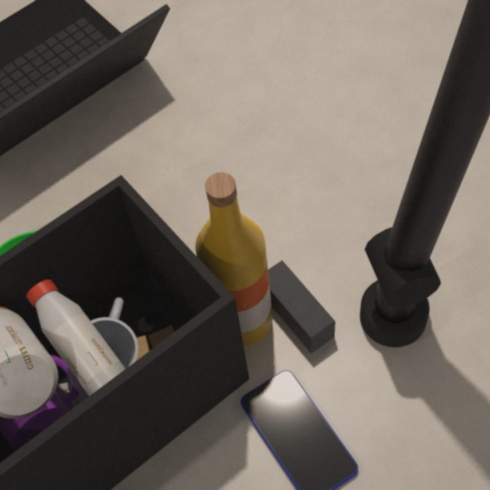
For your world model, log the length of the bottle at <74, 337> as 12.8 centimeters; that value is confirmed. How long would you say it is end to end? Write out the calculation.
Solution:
True size: about 12.8 cm (given)
There's nothing to calculate: the length is 12.8 cm.
